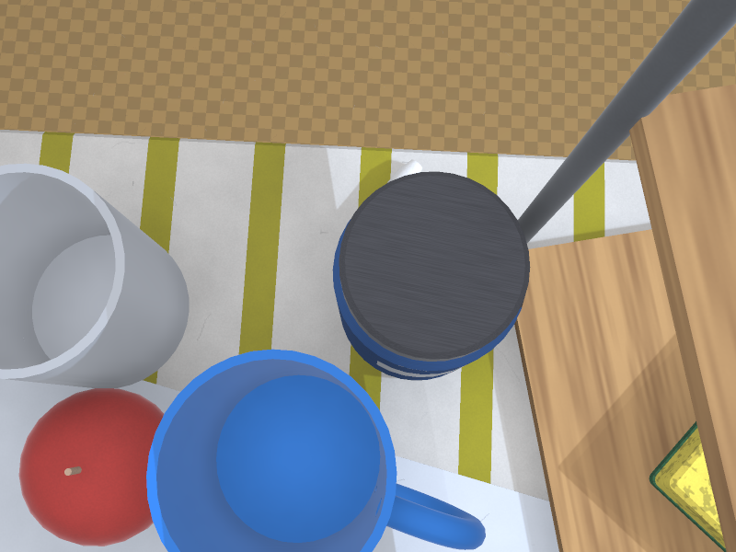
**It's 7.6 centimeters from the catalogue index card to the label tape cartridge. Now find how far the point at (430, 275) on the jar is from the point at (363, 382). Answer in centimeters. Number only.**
10.8

